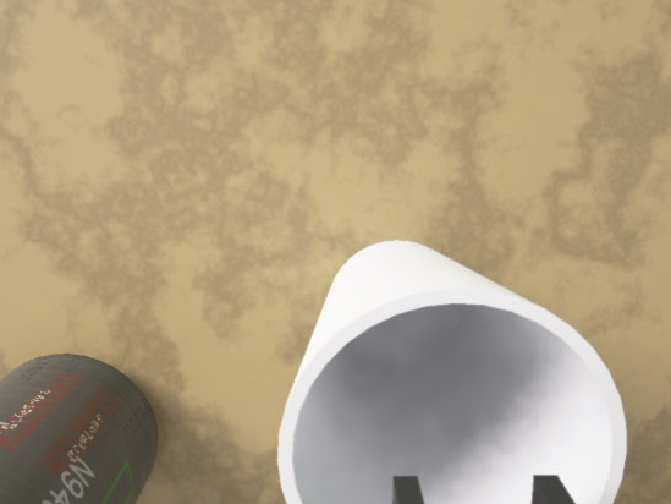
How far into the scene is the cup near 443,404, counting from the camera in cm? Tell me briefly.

The depth at the cup near 443,404 is 20.2 centimetres.

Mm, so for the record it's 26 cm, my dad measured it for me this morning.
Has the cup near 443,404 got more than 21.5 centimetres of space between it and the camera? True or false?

true

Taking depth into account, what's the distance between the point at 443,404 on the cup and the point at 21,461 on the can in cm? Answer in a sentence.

Measured point to point, the point at 443,404 on the cup and the point at 21,461 on the can are 16 centimetres apart.

